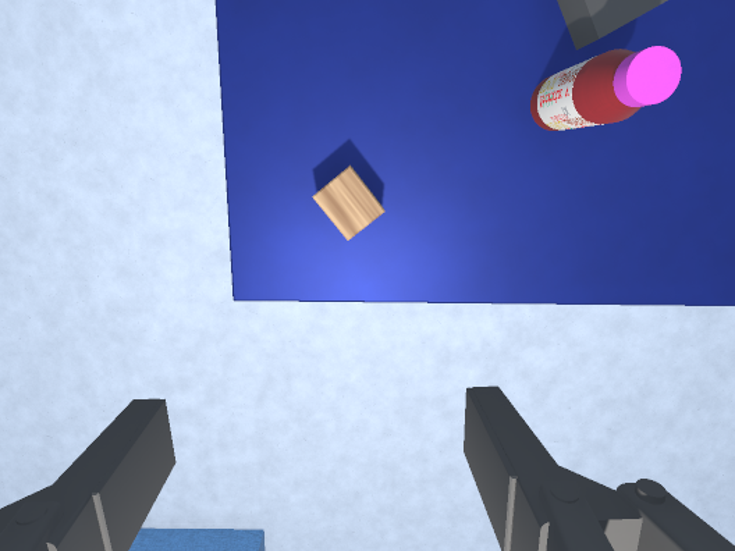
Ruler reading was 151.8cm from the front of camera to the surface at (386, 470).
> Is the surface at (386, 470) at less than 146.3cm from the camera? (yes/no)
no
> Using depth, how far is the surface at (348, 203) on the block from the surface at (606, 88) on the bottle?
I get 19.1cm.
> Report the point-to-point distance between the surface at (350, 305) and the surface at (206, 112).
It comes to 67.5cm.
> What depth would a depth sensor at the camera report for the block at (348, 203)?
Depth: 36.5cm.
